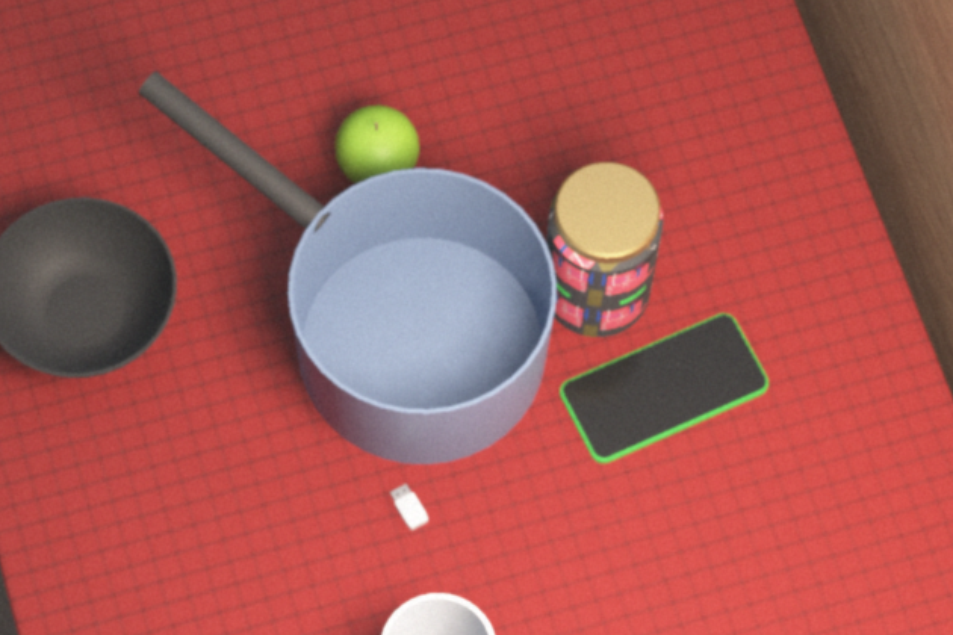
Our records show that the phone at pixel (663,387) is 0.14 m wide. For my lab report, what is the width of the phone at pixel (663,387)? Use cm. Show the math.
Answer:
True size = 14.0 cm (given)
So the width is 14.0 cm.
